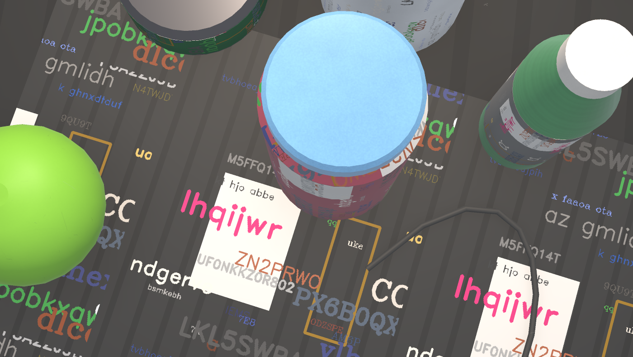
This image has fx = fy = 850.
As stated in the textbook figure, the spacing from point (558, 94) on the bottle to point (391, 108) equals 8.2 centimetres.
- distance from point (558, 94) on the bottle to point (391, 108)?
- Using the given value, 8.2 centimetres.
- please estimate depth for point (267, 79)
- The camera is 32.6 centimetres from point (267, 79).
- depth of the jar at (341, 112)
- Depth: 32.4 centimetres.
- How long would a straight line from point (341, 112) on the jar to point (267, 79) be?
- I get 3.1 centimetres.
